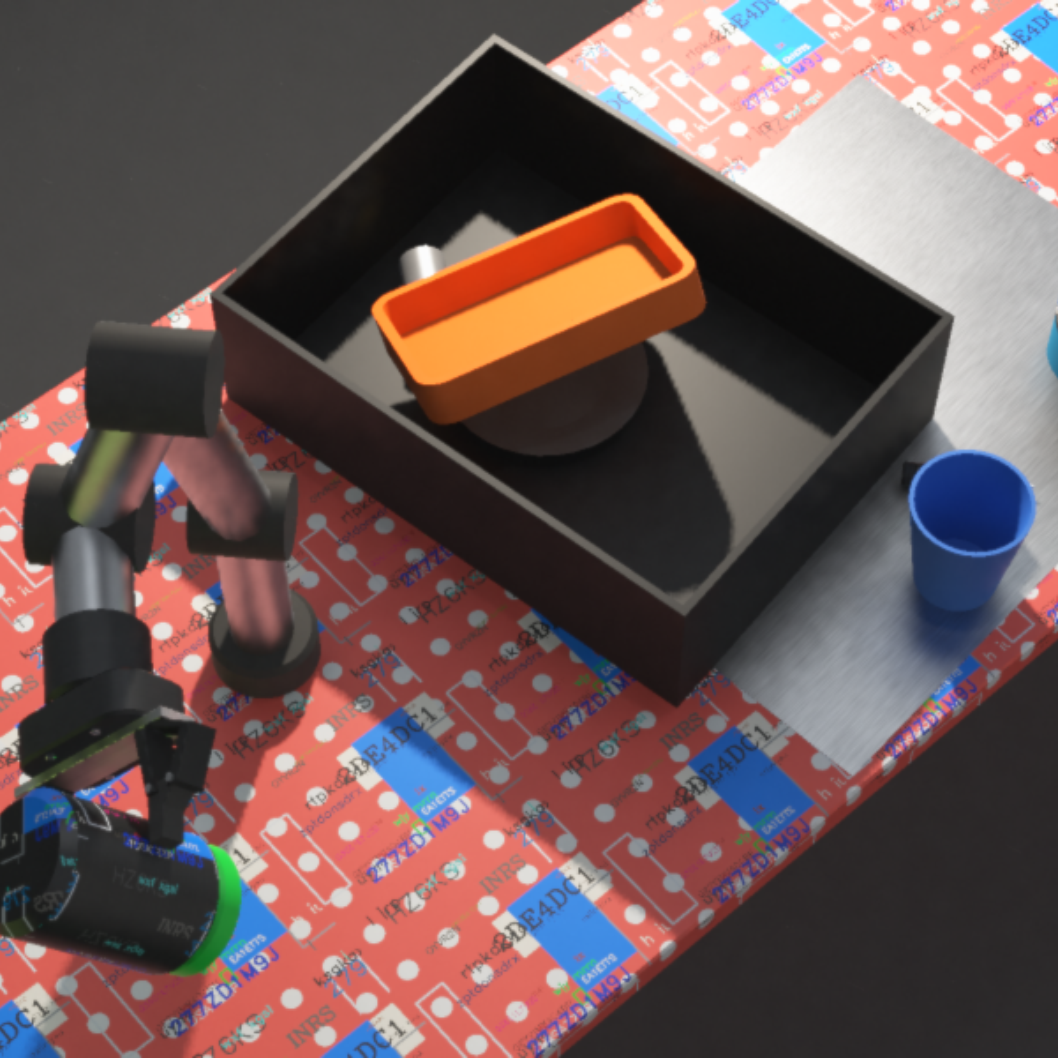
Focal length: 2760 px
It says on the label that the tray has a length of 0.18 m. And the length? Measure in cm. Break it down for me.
True span = 18.0 cm (your figure)
So the length is 18.0 cm.
